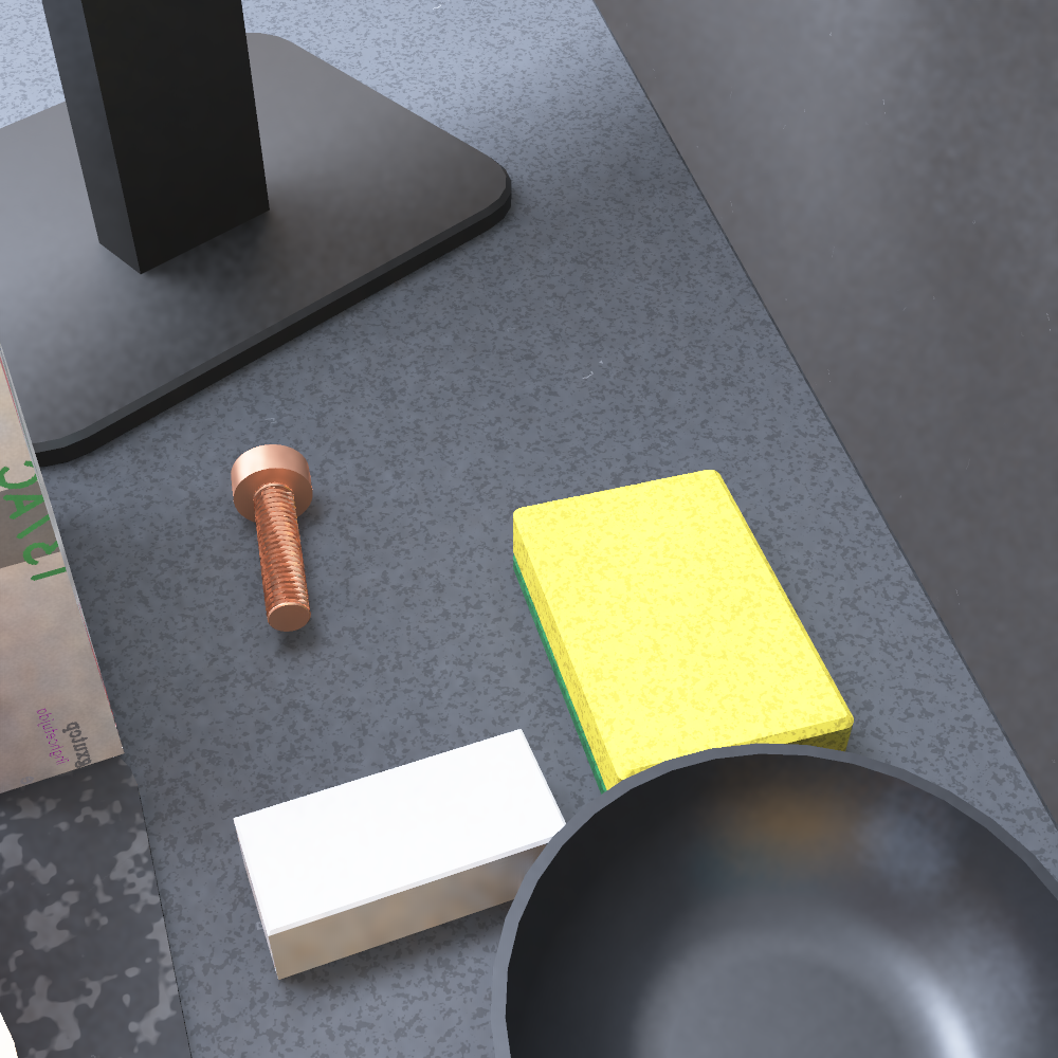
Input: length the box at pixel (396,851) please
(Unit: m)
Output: About 0.072 m.
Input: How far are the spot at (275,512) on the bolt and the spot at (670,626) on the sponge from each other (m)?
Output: That's roughly 0.118 m.
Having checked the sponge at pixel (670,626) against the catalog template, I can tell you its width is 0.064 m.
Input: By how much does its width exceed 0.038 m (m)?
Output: It works out to 0.026 m.
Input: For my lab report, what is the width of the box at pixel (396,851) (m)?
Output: 0.038 m
